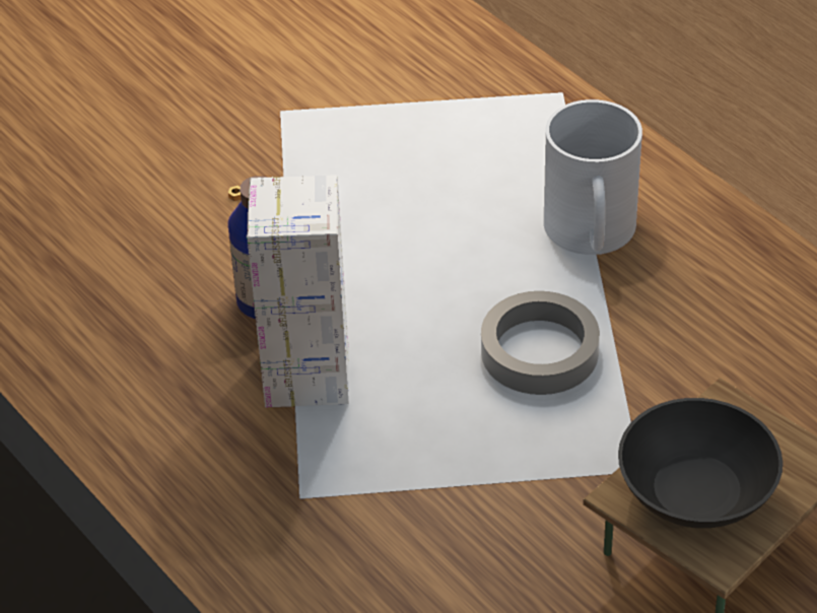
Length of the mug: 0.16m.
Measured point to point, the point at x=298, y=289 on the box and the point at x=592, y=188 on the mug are 0.36m apart.
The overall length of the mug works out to 0.16m.
